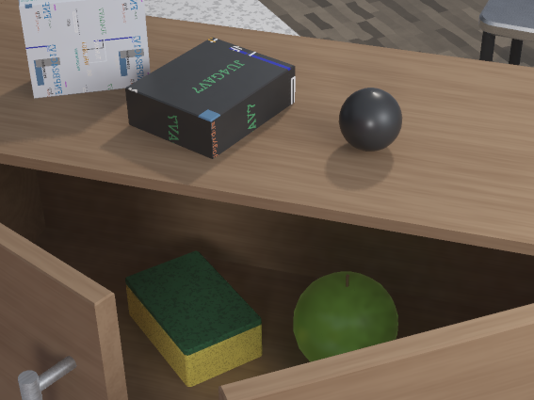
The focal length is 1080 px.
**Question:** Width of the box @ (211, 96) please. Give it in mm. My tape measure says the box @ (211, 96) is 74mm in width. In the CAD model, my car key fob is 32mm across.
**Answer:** 74mm.

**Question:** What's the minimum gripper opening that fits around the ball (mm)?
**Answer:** Roughly 29mm.

